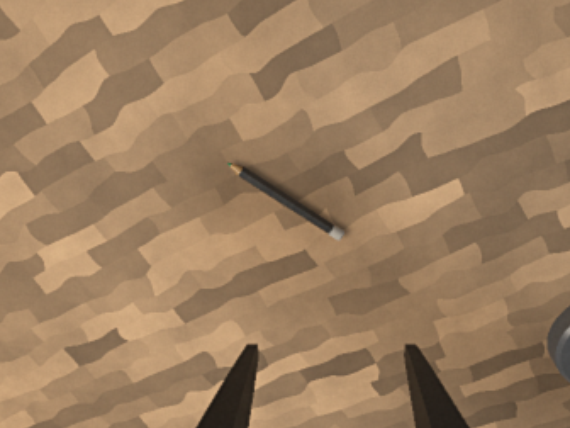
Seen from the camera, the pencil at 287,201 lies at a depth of 0.338 meters.
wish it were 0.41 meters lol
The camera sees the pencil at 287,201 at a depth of 0.338 meters.
